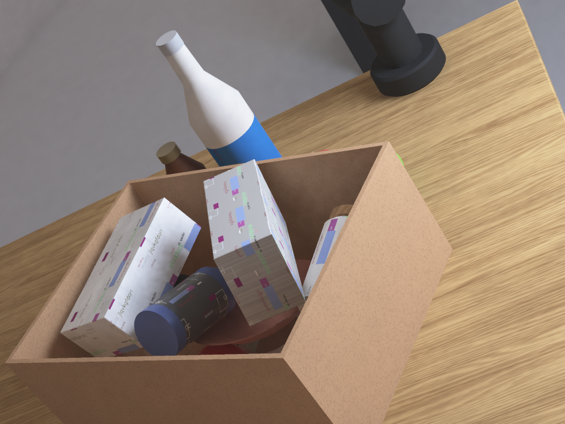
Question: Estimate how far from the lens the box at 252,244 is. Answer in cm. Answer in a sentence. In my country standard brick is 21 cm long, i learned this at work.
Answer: It's about 114.9 centimeters away.

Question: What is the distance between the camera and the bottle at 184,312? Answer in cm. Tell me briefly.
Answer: Approximately 124.5 centimeters.

